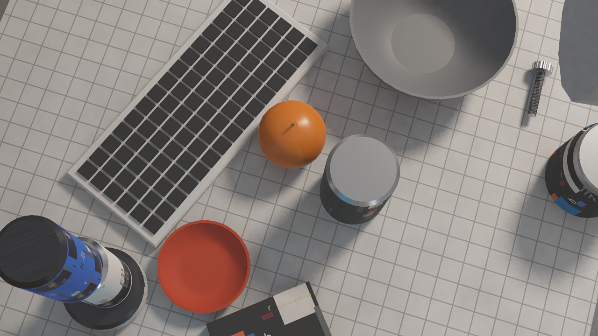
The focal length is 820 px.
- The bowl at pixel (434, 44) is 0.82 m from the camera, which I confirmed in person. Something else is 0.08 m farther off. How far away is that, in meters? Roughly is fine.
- 0.9 m
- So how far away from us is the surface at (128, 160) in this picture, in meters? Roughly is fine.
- 0.77 m
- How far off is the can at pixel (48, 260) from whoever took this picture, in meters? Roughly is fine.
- 0.5 m
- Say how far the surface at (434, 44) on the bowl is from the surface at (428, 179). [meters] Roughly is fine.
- 0.14 m
